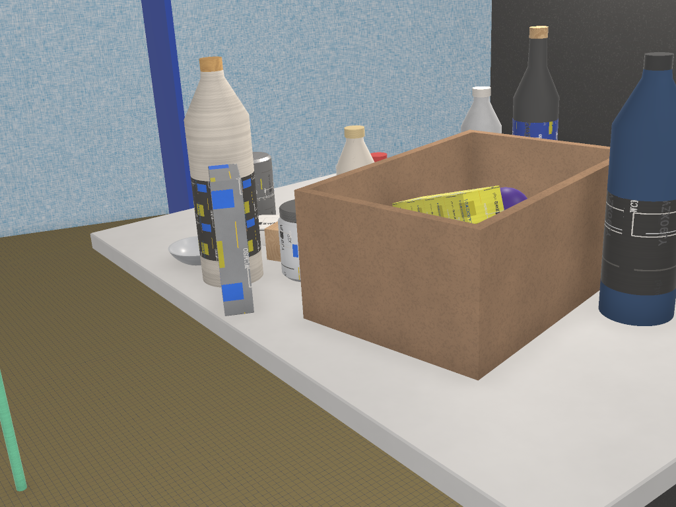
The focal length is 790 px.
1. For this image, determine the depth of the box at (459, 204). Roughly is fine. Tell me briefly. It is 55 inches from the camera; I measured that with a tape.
Along the camera's viewing axis, the box at (459, 204) is 55 inches out.
